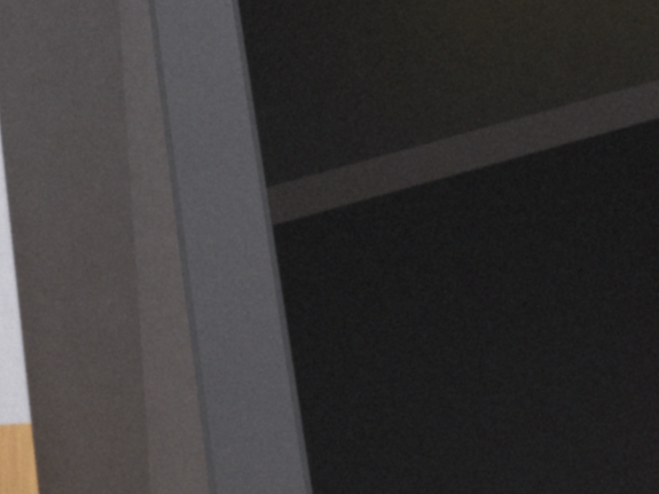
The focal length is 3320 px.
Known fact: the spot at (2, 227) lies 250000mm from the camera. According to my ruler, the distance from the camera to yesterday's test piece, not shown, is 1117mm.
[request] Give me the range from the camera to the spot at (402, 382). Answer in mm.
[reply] About 963mm
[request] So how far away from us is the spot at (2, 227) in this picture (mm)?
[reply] About 2295mm, going by the photo. Is 250000mm a typo?
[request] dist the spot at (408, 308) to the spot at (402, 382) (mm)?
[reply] About 28mm
